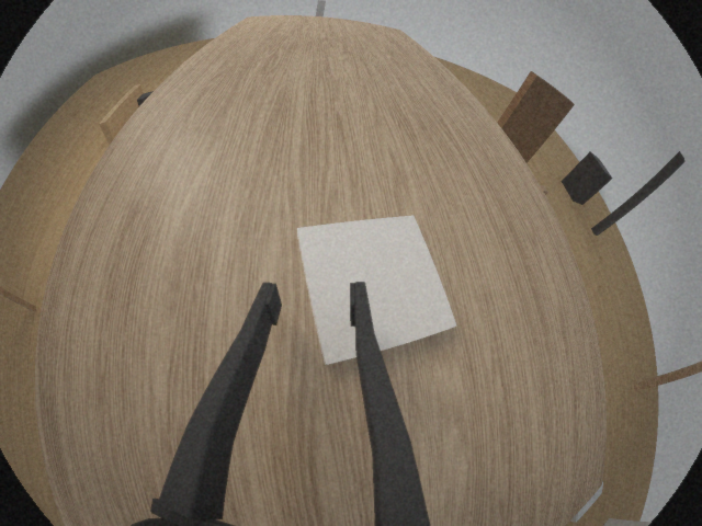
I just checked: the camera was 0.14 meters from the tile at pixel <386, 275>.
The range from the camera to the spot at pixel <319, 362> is 0.12 meters.
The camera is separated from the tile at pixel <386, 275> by 0.14 meters.
